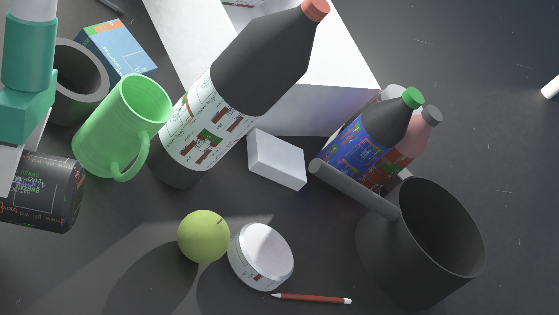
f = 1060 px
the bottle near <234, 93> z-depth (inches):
48.5
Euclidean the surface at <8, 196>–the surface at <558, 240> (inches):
45.6
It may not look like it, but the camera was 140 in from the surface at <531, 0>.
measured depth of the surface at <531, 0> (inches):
140
